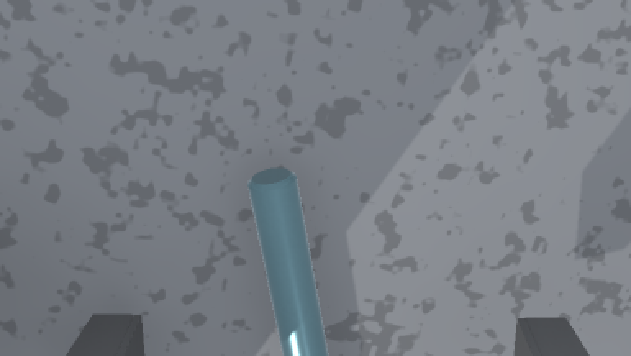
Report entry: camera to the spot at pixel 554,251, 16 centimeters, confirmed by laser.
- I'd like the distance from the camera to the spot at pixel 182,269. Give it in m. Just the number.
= 0.15
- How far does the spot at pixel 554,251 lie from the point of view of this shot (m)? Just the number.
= 0.16
